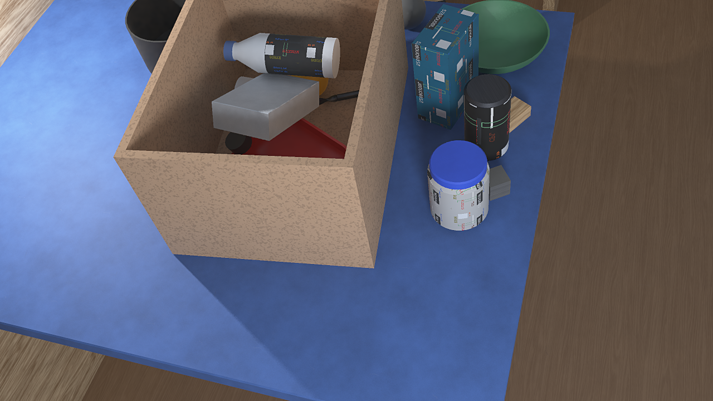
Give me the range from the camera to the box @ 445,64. It's about 1027 mm away.
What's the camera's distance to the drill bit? Looks like 1190 mm.
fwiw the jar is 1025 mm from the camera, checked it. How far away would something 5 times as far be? It works out to 5125 mm.
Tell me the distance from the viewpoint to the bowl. Depth: 1359 mm.
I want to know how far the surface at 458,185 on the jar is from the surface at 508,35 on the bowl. I get 464 mm.
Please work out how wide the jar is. 87 mm wide.
